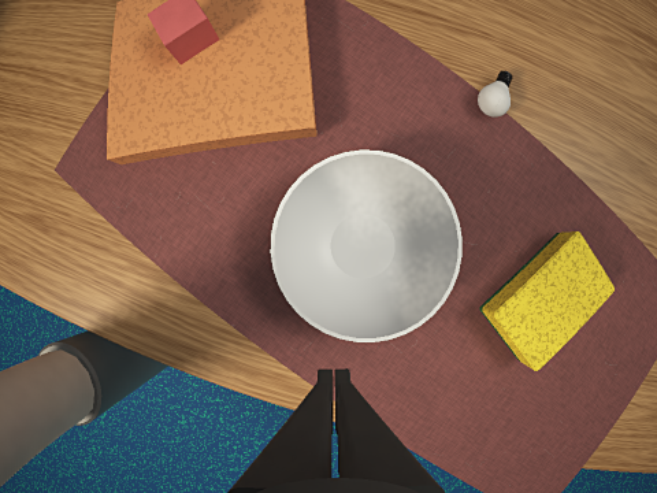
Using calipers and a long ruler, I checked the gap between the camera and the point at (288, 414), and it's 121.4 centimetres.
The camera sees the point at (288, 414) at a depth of 121.4 centimetres.
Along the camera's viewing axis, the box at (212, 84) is 36.5 centimetres out.
